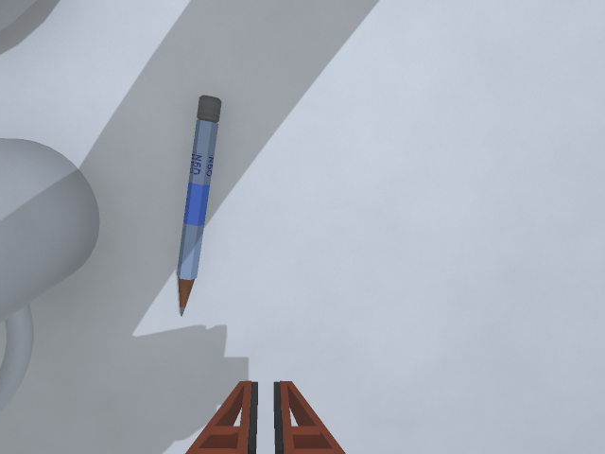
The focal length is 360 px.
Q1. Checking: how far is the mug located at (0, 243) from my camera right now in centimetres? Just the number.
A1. 10

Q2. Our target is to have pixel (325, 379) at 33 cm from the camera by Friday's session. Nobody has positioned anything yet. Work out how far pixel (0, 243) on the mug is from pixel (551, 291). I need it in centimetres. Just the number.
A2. 23

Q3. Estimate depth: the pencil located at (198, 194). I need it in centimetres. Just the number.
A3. 15

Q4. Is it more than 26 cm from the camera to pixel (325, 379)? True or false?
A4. false

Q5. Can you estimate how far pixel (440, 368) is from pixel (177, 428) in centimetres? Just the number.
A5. 14

